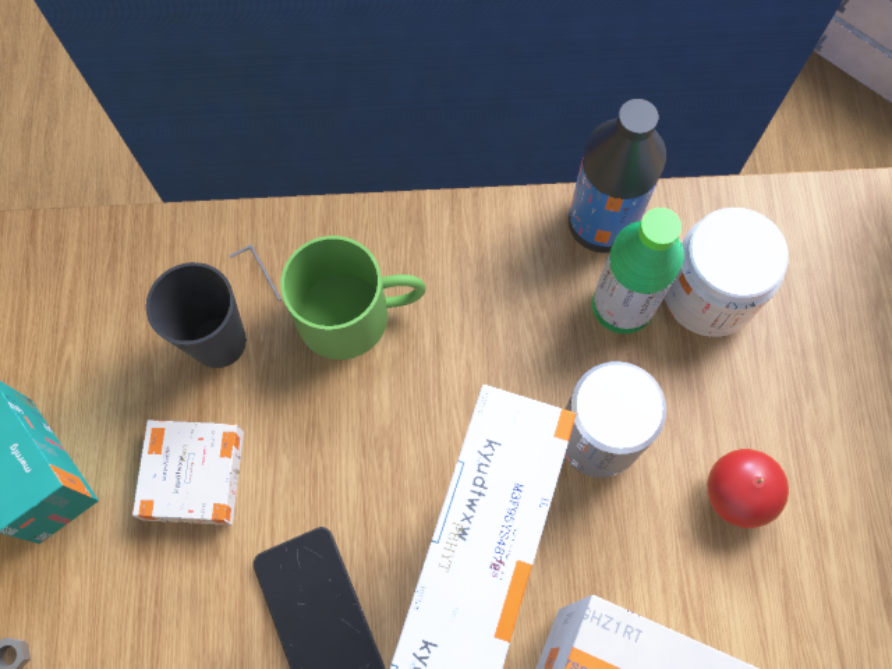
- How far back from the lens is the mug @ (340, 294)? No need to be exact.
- approx. 0.88 metres
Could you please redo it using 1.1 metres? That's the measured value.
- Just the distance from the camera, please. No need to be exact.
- 1.1 metres
